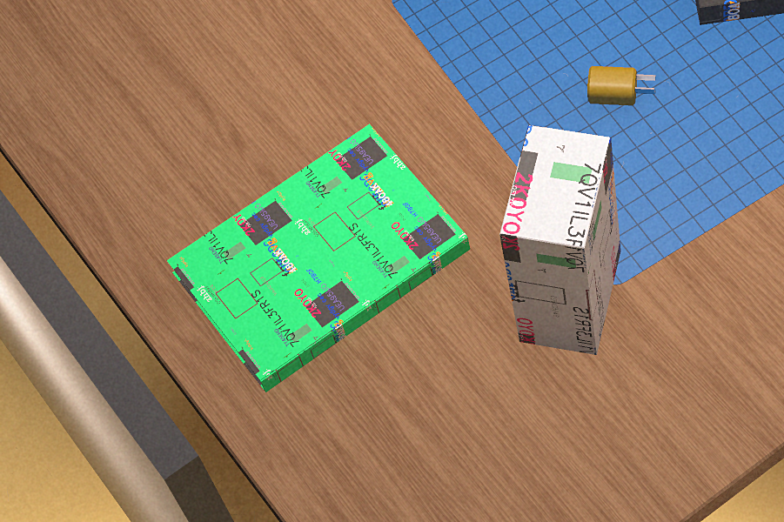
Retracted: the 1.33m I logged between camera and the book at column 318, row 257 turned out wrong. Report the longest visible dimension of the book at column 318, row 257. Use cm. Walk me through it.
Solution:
Depth ≈ 175.9 cm
Opposite edges: (215, 327), (421, 183)
Apparent span = sqrt((421 - 215)^2 + (327 - 183)^2) = 251 px
Focal length ≈ 2190 px
True span = depth * apparent span / focal length = 175.9 * 251 / 2190 = 20.2 cm
